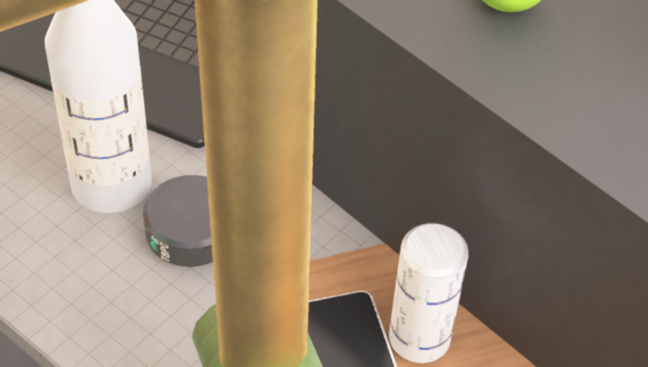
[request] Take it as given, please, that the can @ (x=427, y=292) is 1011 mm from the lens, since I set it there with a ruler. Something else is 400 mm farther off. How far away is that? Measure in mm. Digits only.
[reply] 1411
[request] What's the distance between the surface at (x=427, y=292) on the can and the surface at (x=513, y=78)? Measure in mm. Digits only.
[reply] 181
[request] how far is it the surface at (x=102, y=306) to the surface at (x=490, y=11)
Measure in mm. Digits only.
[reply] 422
